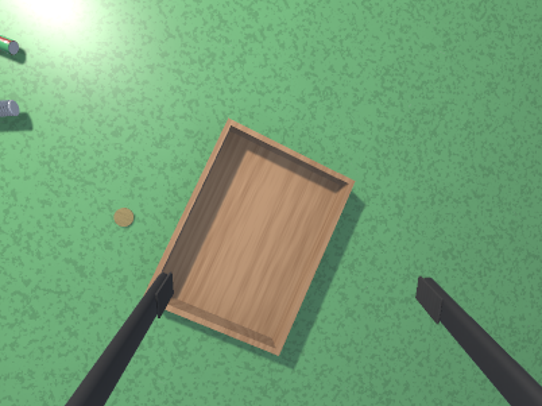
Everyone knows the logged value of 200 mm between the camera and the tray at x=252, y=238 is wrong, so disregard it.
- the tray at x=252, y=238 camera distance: 344 mm
